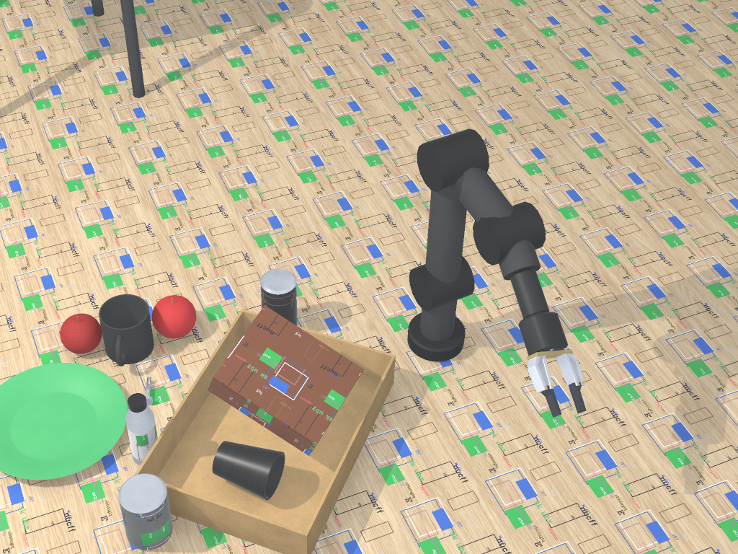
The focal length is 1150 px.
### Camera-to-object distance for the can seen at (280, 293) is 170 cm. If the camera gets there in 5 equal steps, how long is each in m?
0.34 metres

